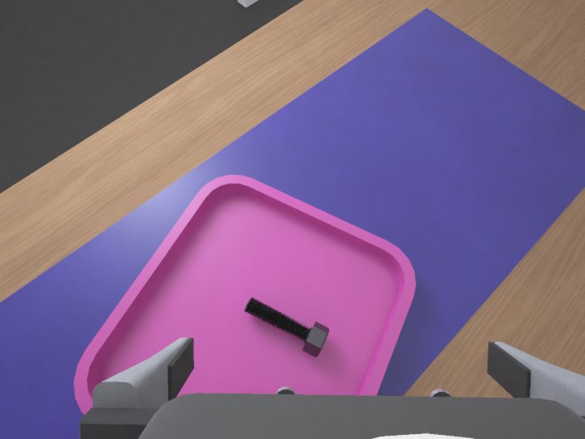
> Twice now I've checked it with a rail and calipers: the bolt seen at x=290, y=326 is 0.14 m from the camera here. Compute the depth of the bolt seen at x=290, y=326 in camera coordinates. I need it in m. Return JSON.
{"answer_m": 0.14}
